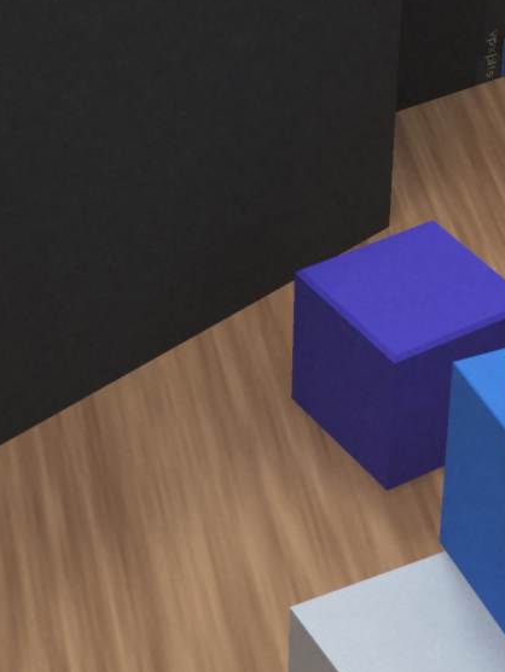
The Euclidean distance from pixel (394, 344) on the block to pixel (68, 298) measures 3.6 in.
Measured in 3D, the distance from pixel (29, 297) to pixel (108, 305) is 1.2 in.
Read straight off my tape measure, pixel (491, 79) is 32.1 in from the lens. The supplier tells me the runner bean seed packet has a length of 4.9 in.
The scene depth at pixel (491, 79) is 32.1 in.
